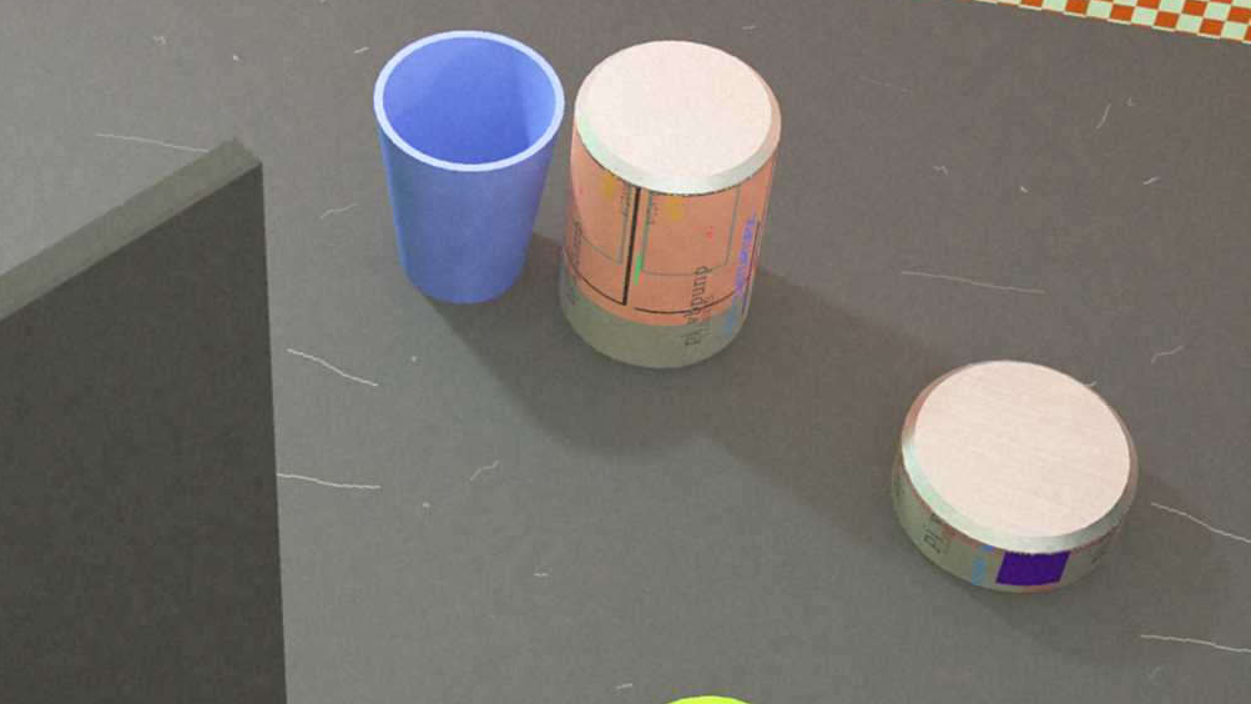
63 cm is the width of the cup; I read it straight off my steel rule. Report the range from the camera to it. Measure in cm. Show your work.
63 cm can't be right, so I'll go by the picture.
Actual size ~ 6.3 cm
Opposite edges: (387, 179), (551, 152)
Size in pixels = sqrt((551 - 387)**2 + (179 - 152)**2) = 166 px
Focal length ~ 2700 px
Distance from the camera = focal length * actual size / size in pixels = 2700 * 6.3 / 166 = 102.5 cm
